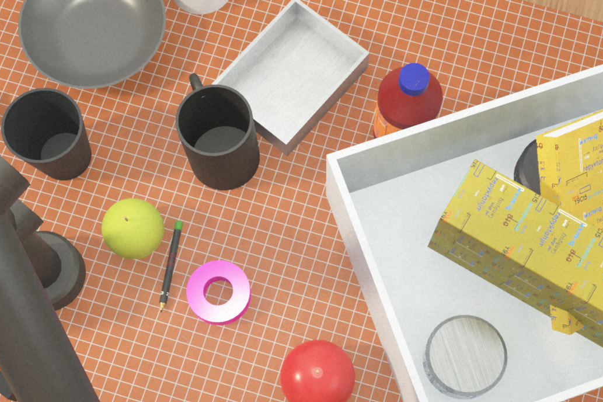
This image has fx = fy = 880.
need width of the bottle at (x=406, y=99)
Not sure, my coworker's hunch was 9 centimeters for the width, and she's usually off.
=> Around 6.9 centimeters
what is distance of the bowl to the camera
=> Around 102.5 centimeters
